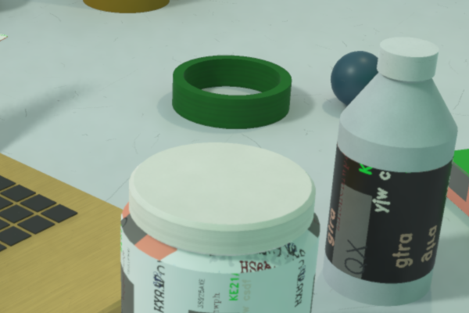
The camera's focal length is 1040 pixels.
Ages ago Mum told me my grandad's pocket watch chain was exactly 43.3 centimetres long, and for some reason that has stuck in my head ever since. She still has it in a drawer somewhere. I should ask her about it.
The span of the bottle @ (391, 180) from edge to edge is 6.1 centimetres.
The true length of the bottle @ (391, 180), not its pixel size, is 14.7 centimetres.
